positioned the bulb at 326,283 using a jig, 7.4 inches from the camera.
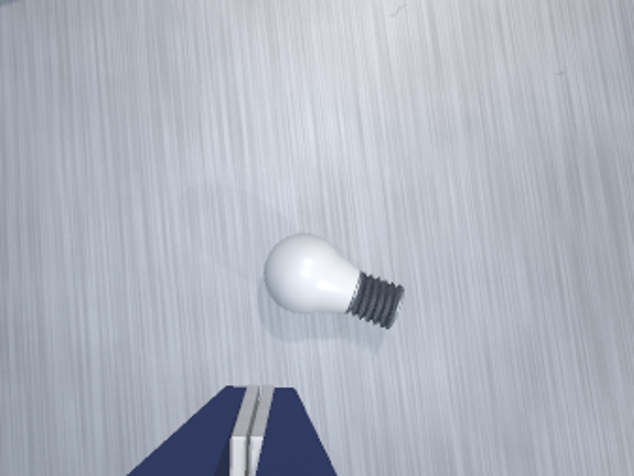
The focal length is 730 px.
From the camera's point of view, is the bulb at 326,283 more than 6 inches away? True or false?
true
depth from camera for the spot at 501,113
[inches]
about 8.4 inches
